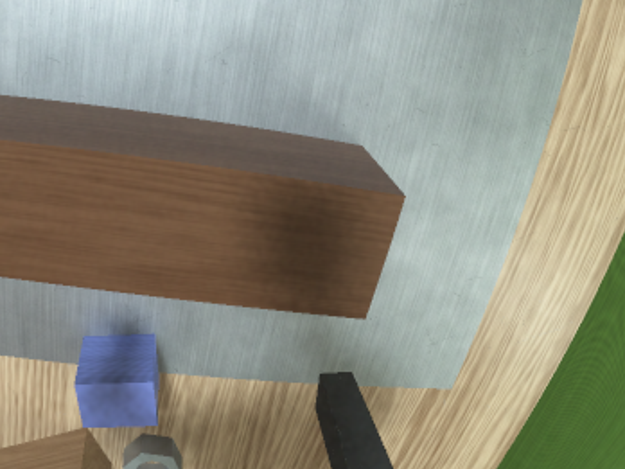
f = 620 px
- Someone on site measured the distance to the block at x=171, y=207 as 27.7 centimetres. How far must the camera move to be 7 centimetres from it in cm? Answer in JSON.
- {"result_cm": 20.7}
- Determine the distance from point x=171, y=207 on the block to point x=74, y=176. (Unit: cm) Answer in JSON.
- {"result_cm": 4.7}
